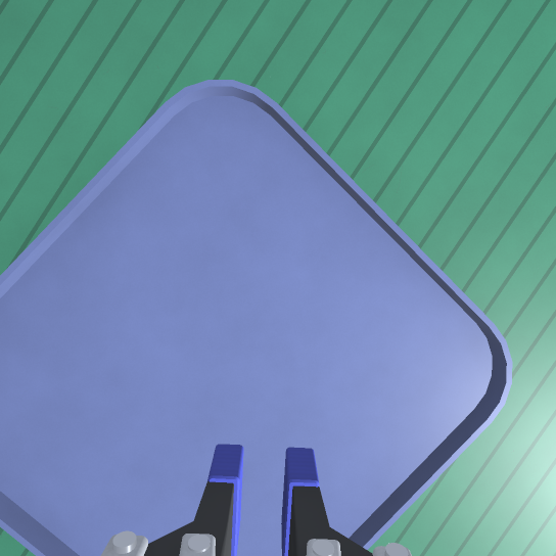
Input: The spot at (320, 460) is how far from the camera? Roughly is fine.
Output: 0.28 meters
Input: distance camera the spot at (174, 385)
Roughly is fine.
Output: 0.27 meters
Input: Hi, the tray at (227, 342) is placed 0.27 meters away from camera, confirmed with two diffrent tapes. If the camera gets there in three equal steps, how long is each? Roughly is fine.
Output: 0.09 meters
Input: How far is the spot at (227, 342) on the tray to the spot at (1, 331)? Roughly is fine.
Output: 0.13 meters
